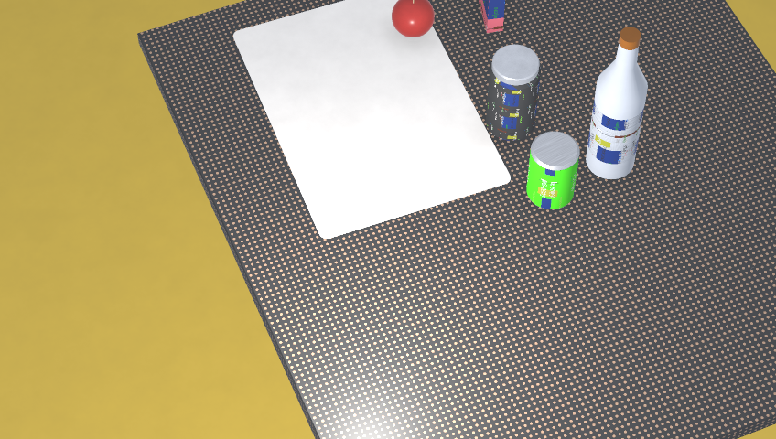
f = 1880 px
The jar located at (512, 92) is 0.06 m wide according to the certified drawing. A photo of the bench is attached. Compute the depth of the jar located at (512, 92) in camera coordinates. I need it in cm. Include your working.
Physical size = 6.0 cm (given)
Opposite edges: (488, 90), (537, 95)
Size in the image = sqrt((537 - 488)**2 + (95 - 90)**2) = 49 px
Depth = focal length * physical size / size in the image = 1880 * 6.0 / 49 = 230.2 cm
